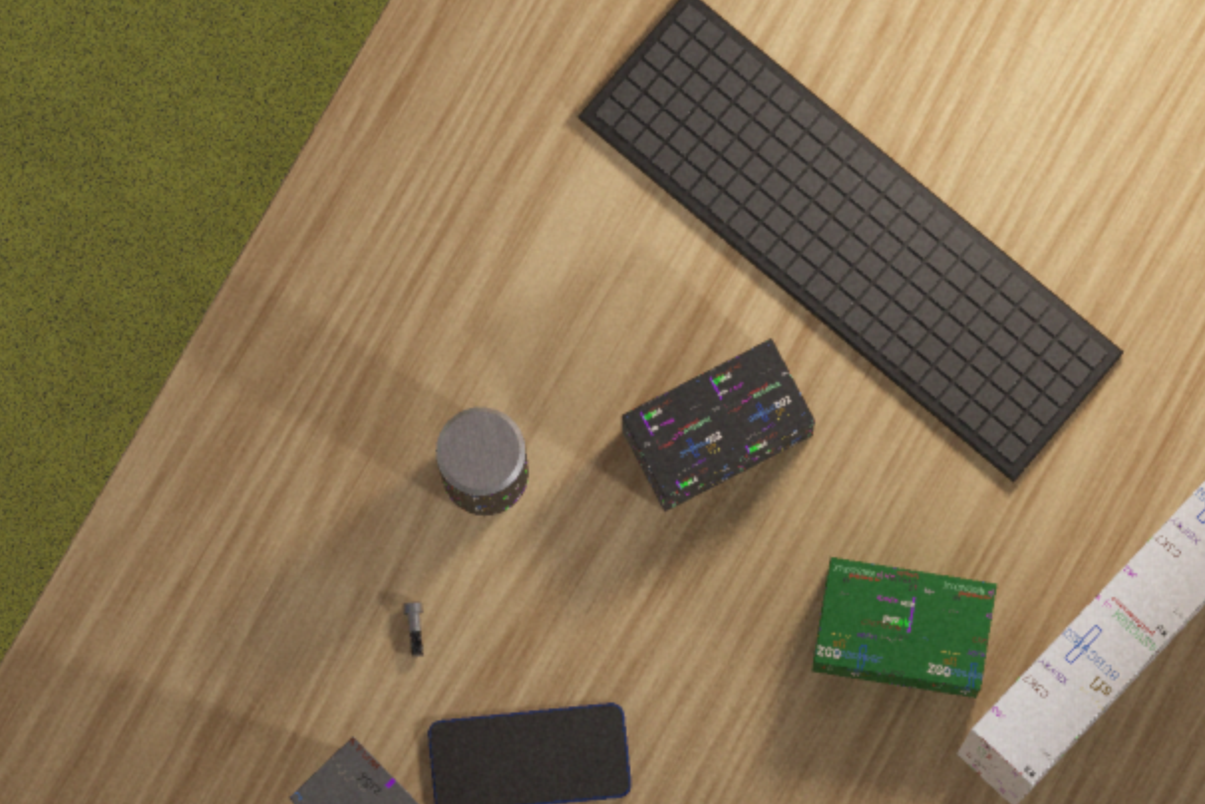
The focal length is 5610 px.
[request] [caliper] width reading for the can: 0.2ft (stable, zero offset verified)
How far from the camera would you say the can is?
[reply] 12.8ft
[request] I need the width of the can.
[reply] 0.2ft
